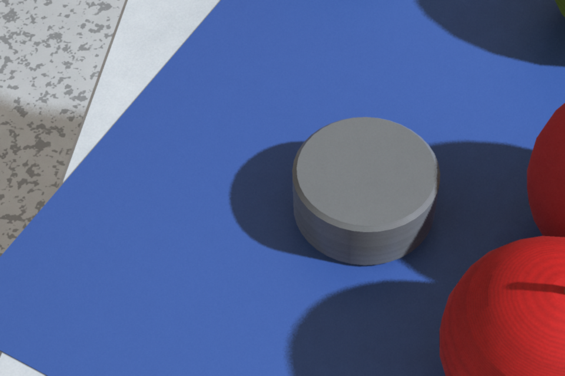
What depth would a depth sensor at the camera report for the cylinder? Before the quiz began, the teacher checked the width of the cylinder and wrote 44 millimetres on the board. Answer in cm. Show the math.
True size = 4.4 cm (as stated)
Edge pixels: (293, 190), (438, 190)
Size in pixels = 438 - 293 = 145 px
Focal length ≈ 990 px
Distance from the camera = focal length * true size / size in pixels = 990 * 4.4 / 145 = 30.0 cm
